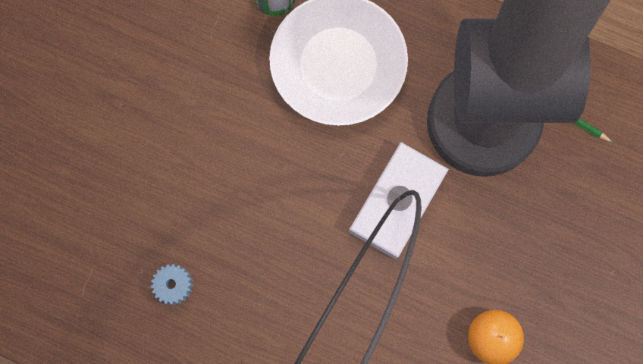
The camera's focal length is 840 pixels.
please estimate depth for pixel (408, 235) 99 cm
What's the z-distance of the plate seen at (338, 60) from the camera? 106 cm
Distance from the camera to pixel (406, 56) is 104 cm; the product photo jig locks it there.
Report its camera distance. 104 cm
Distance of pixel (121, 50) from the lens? 107 cm
